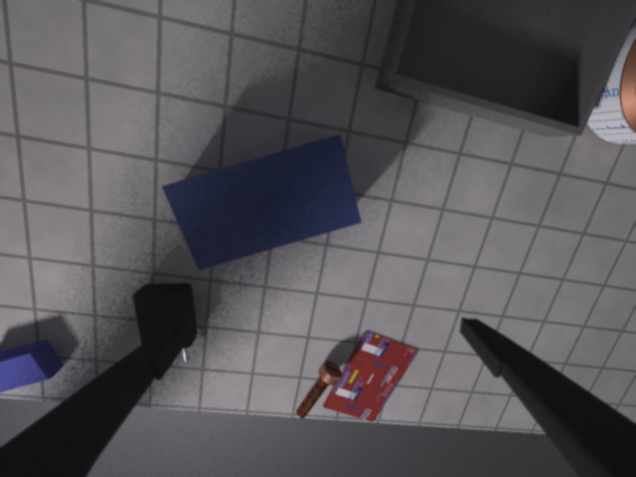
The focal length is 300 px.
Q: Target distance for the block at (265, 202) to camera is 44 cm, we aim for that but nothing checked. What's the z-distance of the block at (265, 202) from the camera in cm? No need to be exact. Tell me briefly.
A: Roughly 17 cm.
